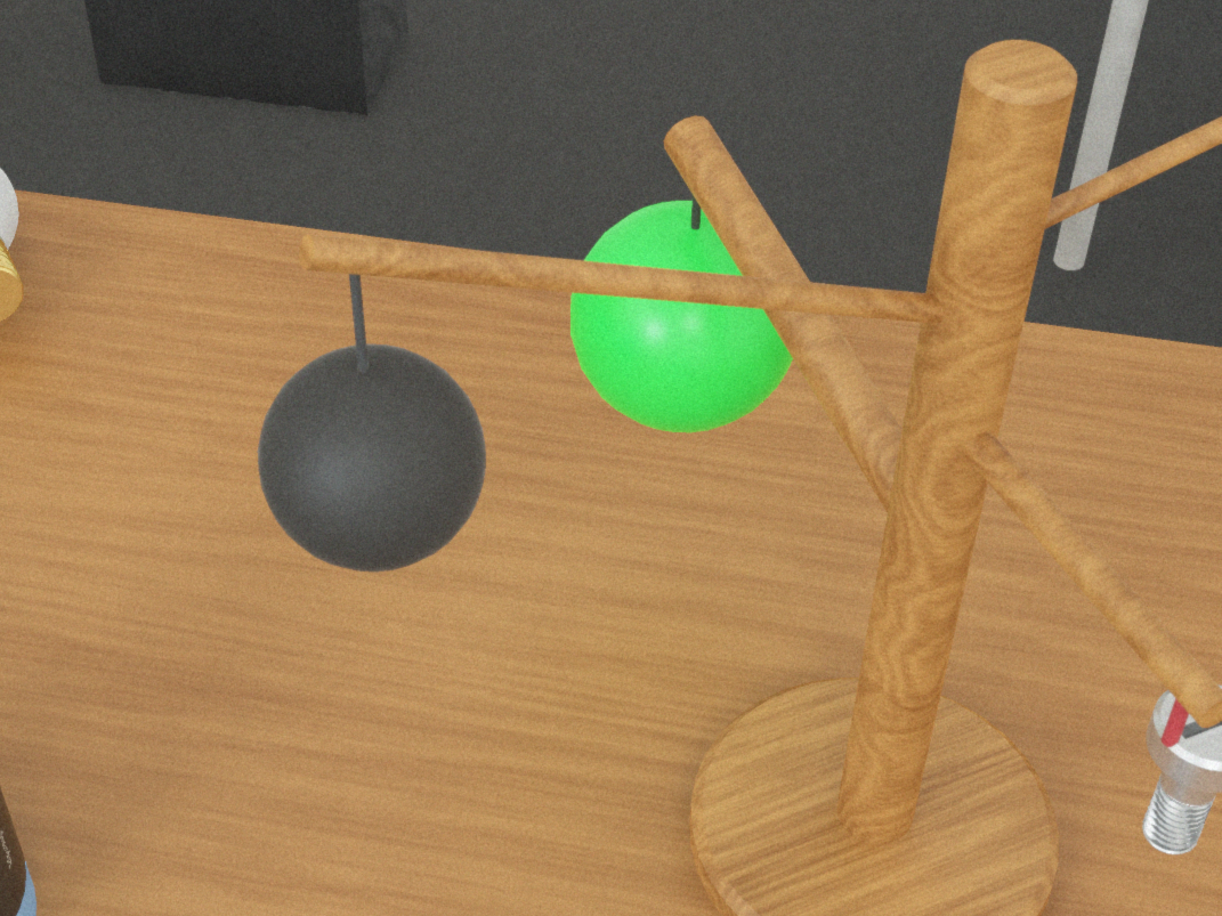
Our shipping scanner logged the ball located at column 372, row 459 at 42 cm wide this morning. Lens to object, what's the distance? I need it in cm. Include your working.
42 cm can't be right, so I'll go by the picture.
Real size: about 4.2 cm
Opposite edges: (291, 378), (452, 539)
Apparent size = sqrt((452 - 291)^2 + (539 - 378)^2) = 228 px
Focal length: about 1940 px
Distance from the camera = focal length * real size / apparent size = 1940 * 4.2 / 228 = 35.7 cm
